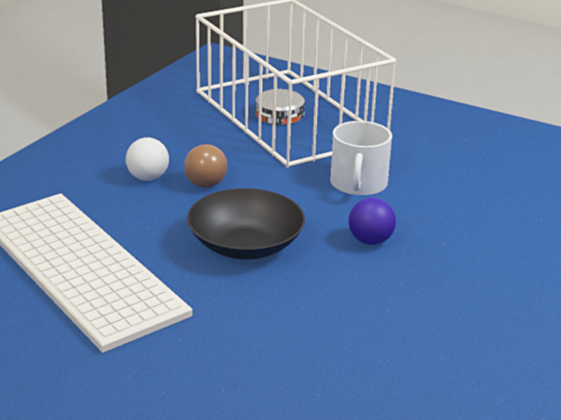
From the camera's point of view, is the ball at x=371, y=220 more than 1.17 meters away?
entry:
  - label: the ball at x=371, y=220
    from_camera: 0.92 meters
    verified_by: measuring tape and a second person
no
